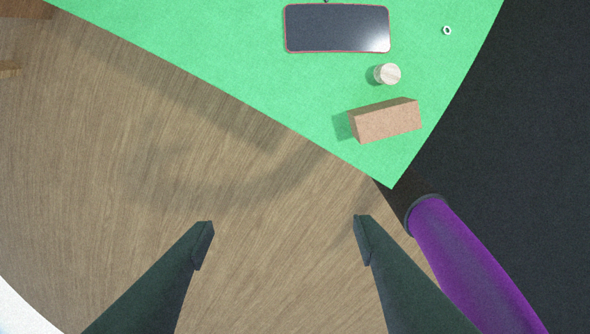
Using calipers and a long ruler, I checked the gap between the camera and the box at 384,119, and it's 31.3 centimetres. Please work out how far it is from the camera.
31.3 centimetres
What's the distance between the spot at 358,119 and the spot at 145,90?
128.3 centimetres
